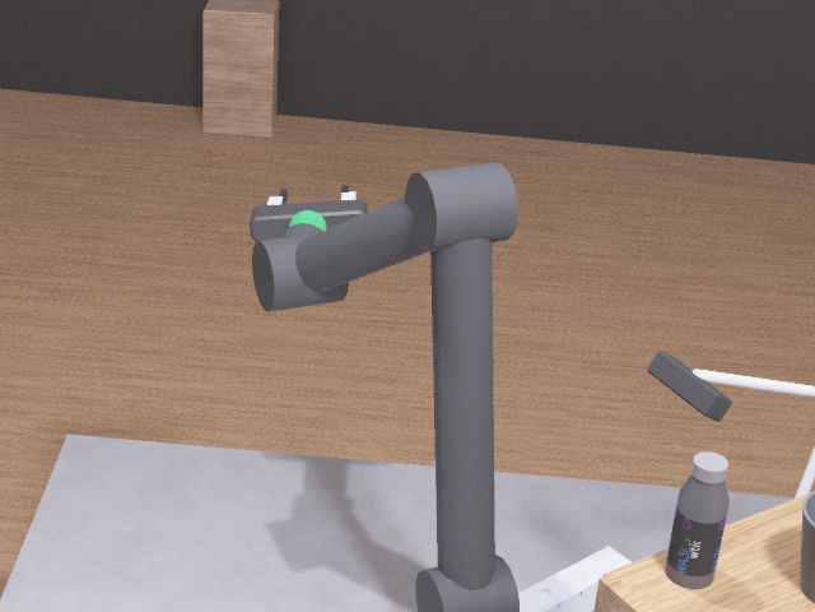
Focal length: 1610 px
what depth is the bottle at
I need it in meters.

1.43 metres.

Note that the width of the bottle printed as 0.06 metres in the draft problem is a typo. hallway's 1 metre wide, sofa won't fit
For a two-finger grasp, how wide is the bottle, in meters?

0.04 metres.

